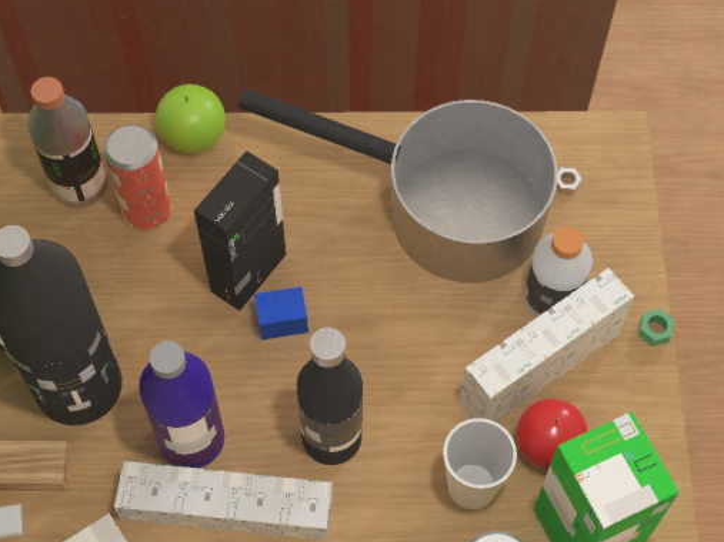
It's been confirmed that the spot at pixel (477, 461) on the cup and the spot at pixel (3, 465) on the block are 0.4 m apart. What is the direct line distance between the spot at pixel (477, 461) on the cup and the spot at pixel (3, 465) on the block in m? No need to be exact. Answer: 0.4
